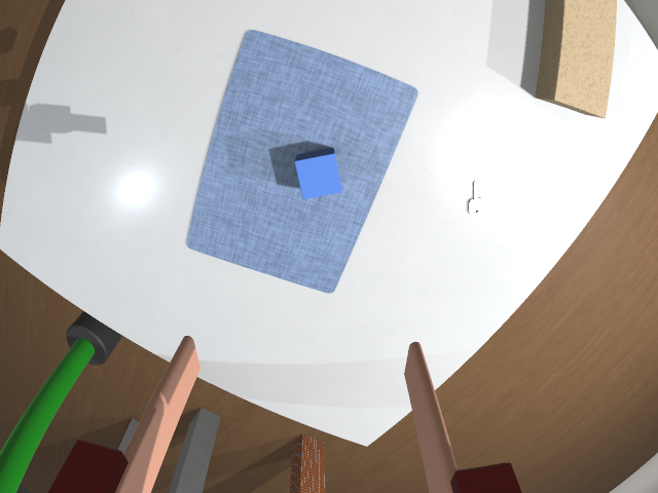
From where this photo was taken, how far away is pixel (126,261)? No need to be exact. 18in
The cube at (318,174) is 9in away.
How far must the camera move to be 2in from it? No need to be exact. 7in
